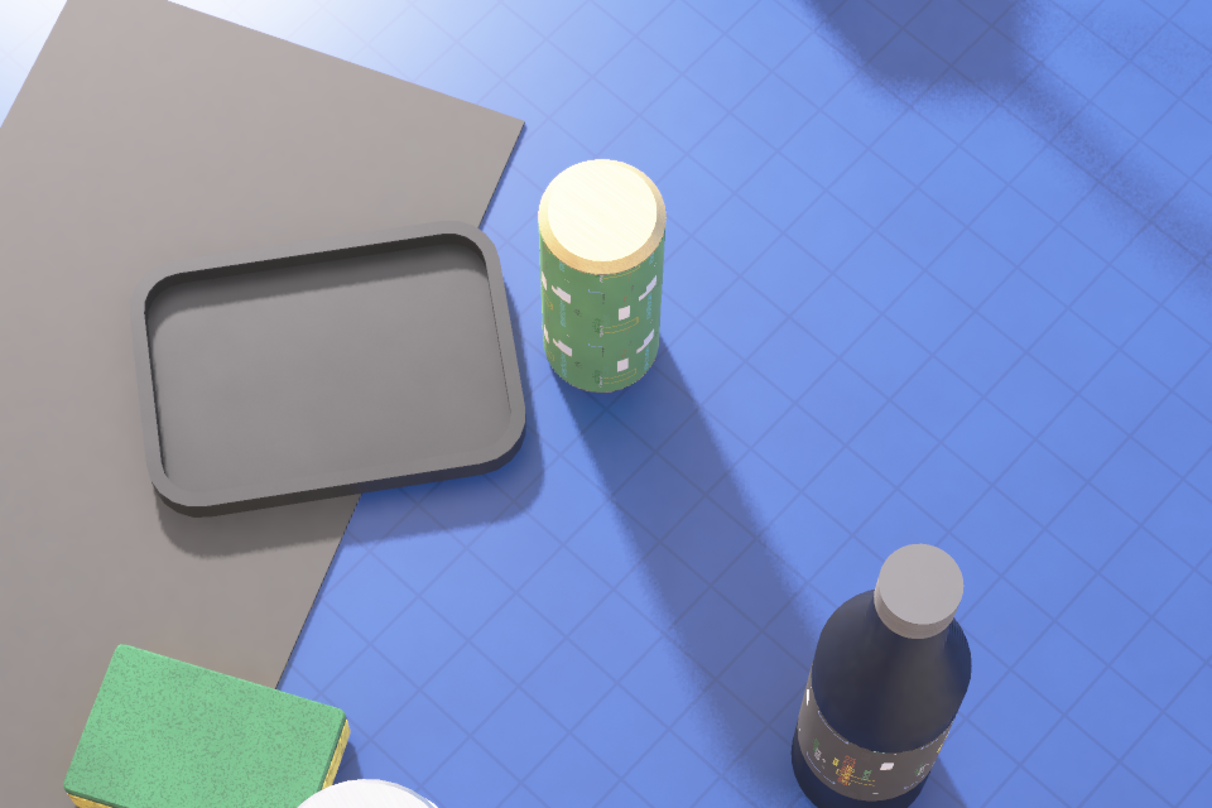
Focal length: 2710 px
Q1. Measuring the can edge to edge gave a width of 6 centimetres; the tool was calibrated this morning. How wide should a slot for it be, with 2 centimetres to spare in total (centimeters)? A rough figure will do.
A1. 8 centimetres.

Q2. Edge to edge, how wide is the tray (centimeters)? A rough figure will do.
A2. Approximately 20 centimetres.

